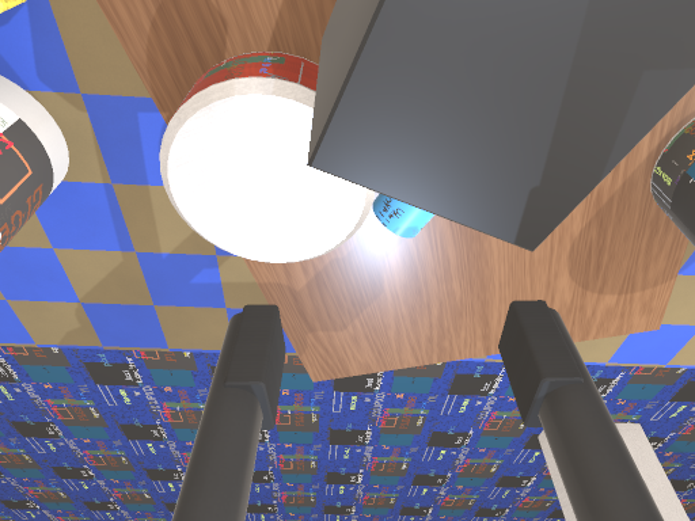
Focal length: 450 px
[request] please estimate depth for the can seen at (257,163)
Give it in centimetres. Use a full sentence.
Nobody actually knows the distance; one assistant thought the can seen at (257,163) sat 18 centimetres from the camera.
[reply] The can seen at (257,163) has a depth from the camera of 16.7 centimetres.
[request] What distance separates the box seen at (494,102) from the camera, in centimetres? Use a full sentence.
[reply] The distance between the lens and the box seen at (494,102) is 9 centimetres.
